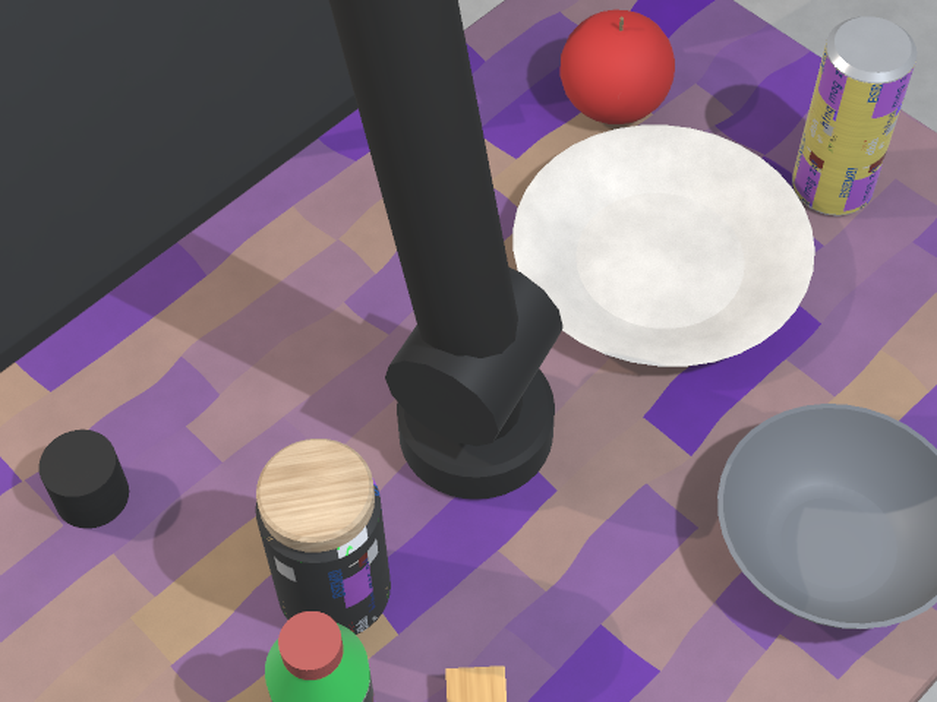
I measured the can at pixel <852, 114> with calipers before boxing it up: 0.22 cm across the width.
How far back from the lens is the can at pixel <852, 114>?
95.2 cm
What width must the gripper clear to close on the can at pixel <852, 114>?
About 5.2 cm, going by the photo. Is 0.22 cm a typo?
